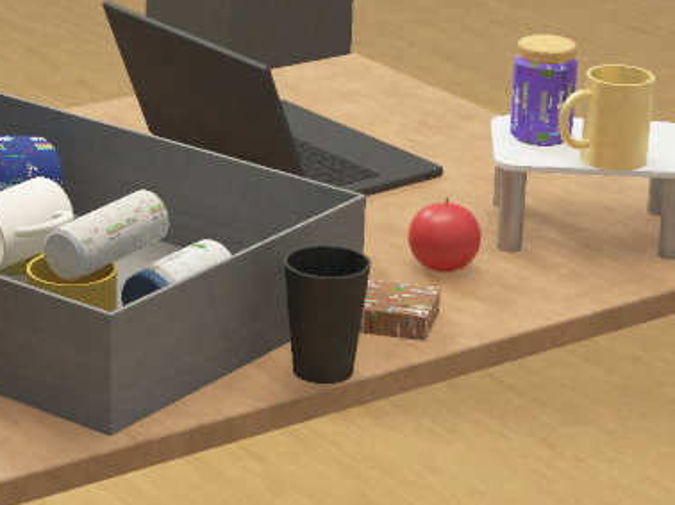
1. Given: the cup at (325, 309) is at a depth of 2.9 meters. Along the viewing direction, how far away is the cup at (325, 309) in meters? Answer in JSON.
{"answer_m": 2.9}
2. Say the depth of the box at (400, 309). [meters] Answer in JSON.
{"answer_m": 3.08}
